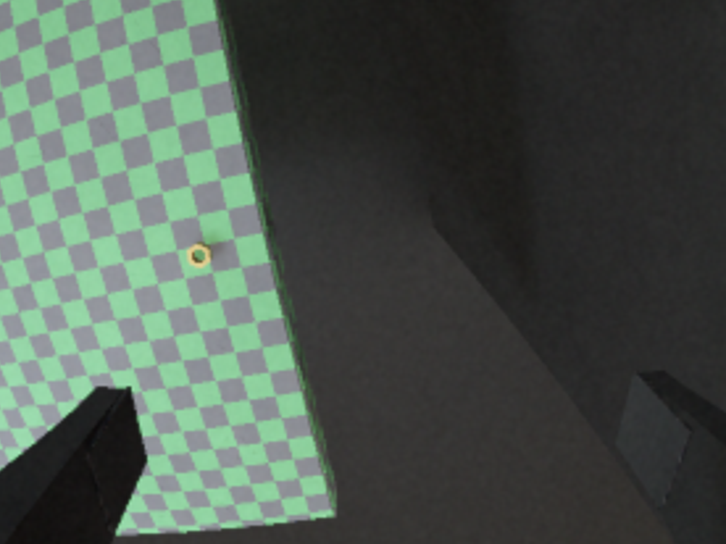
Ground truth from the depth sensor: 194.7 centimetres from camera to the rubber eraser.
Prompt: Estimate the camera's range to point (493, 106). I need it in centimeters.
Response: 42.3 centimetres or so.

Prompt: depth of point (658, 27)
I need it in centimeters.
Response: Depth: 17.9 centimetres.

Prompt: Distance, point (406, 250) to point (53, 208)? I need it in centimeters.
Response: About 68.8 centimetres apart.

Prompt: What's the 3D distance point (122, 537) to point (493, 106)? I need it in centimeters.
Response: It's about 116 centimetres.

